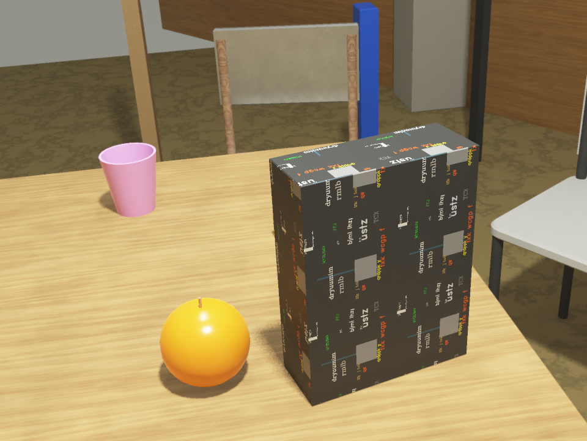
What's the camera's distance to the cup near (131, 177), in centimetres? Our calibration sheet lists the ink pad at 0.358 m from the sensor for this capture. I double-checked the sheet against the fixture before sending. roughly 99.6 cm
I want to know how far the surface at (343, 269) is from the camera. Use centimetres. roughly 62.6 cm
